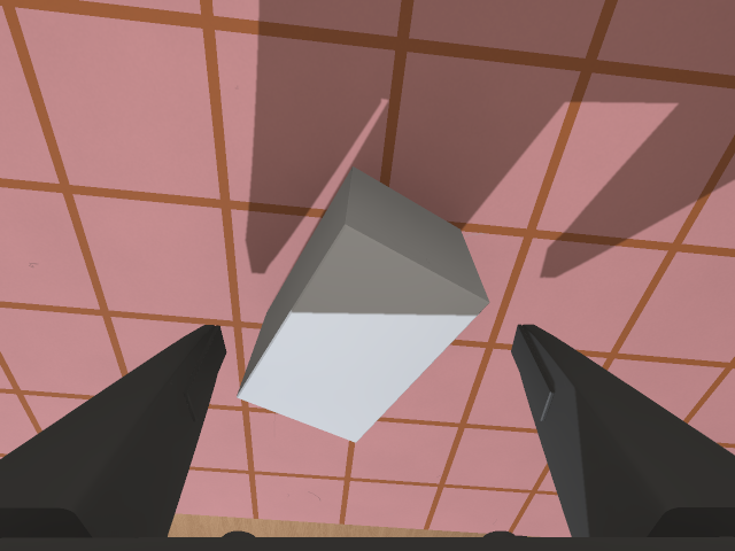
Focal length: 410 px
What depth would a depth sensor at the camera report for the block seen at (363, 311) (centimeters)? 8.7 centimetres.
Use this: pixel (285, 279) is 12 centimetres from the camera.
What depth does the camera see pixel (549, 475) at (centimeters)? 17.2 centimetres.
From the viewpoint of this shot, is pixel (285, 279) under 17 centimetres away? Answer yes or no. Yes.
